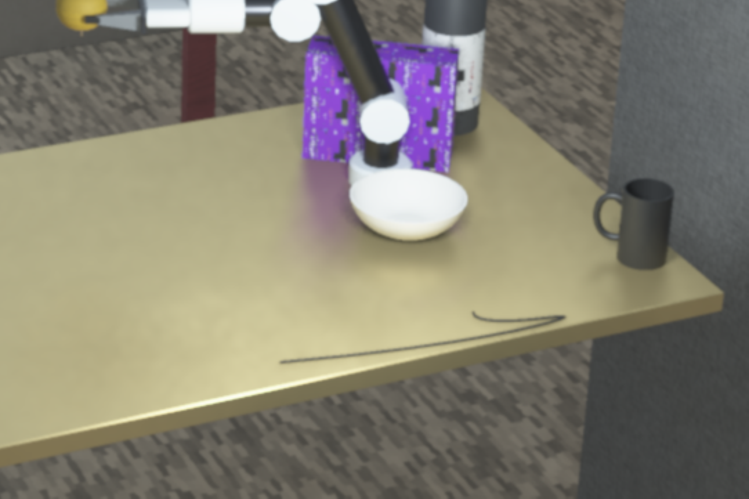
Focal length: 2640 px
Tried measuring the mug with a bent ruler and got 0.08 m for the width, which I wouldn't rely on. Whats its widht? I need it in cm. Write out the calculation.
Depth ~ 344.4 cm
Endpoints: (593, 218), (669, 227)
Size in the image = sqrt((669 - 593)**2 + (227 - 218)**2) = 77 px
Real size = depth * size in the image / focal length = 344.4 * 77 / 2640 = 10.0 cm
